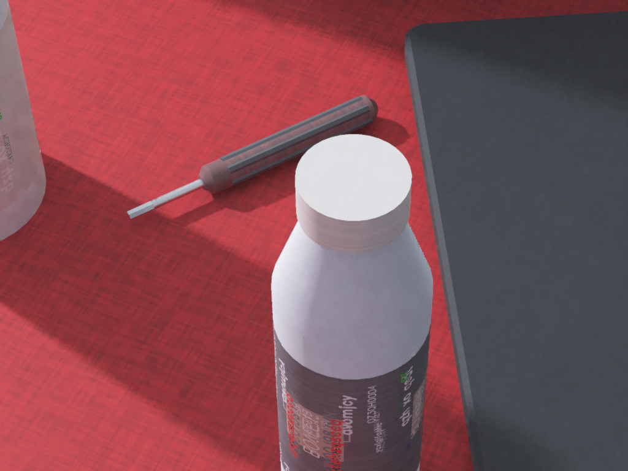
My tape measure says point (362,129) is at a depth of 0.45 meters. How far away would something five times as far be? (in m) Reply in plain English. That comes to 2.25 meters.
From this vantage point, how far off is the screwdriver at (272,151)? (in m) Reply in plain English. It's 0.434 meters away.
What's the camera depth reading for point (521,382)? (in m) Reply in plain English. That's 0.382 meters.
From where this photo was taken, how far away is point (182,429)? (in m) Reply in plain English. That's 0.385 meters.
